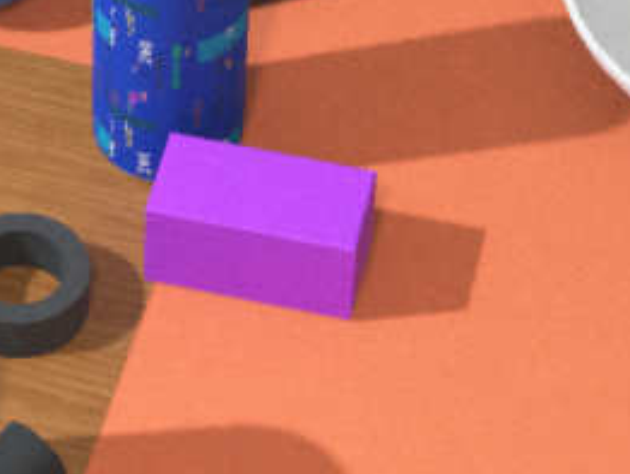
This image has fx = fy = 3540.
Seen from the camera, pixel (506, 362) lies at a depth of 119.4 centimeters.
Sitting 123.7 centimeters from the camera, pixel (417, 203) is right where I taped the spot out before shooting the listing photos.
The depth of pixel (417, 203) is 123.7 centimeters.
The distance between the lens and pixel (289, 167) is 119.4 centimeters.
